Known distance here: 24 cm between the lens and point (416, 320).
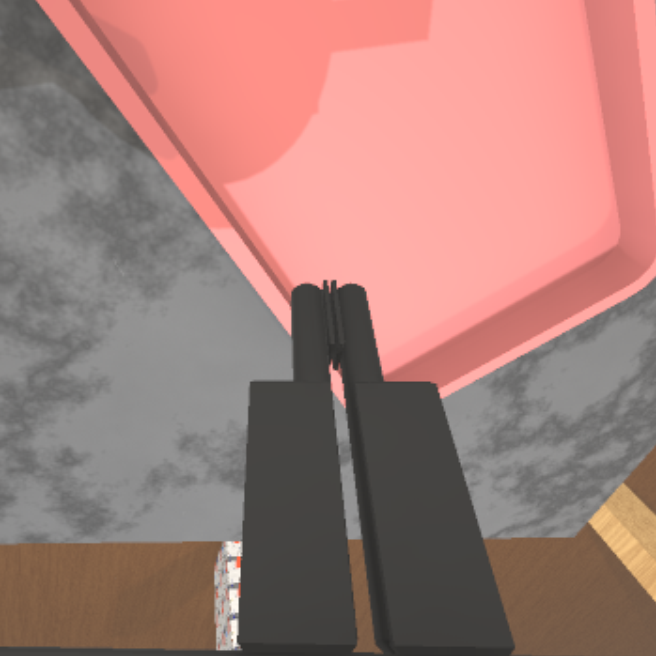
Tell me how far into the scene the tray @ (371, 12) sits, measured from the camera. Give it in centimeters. 13.8 centimeters
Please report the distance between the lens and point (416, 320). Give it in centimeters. 24 centimeters
